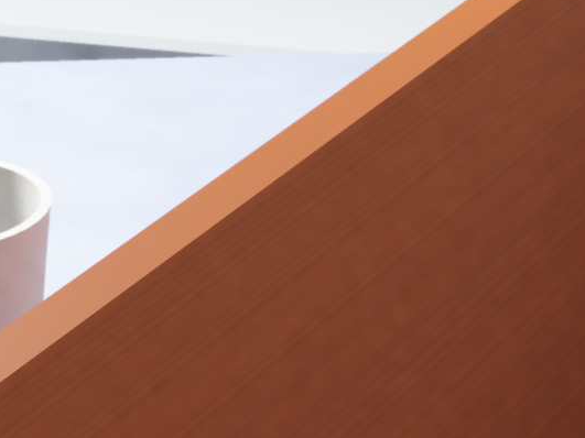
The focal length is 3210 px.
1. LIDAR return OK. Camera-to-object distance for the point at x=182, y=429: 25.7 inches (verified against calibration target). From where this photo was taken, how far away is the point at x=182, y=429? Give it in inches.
25.7 inches.
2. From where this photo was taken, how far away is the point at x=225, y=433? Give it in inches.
26.4 inches.
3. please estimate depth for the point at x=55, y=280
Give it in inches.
44.8 inches.
